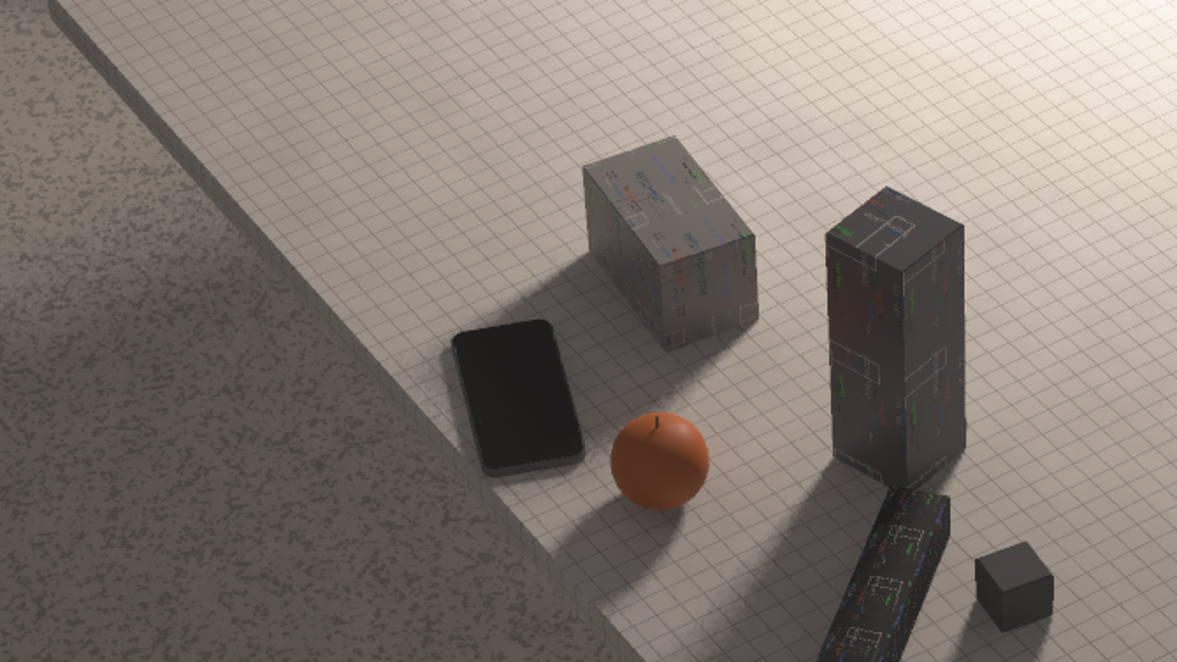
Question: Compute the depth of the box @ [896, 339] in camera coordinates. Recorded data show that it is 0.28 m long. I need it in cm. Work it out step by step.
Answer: True size ≈ 28.0 cm (given)
Edge pixels: (894, 190), (897, 485)
Size in pixels = √((897 - 894)² + (485 - 190)²) = 295 px
Focal length ≈ 4370 px
Depth = focal length · true size / size in pixels = 4370 · 28.0 / 295 = 414.8 cm
